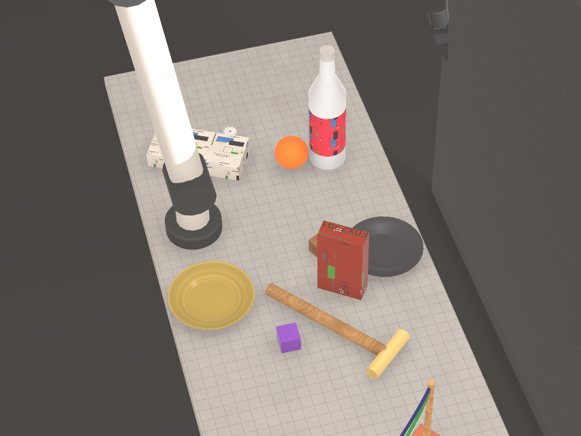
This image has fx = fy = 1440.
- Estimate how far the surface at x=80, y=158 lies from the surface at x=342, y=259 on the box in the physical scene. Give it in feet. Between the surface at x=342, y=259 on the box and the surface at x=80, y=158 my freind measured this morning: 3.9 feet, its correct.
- 3.9 feet
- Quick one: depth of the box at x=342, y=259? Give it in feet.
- 7.4 feet
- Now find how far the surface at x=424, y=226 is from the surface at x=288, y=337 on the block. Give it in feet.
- 3.1 feet
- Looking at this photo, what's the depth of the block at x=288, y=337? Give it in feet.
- 7.4 feet
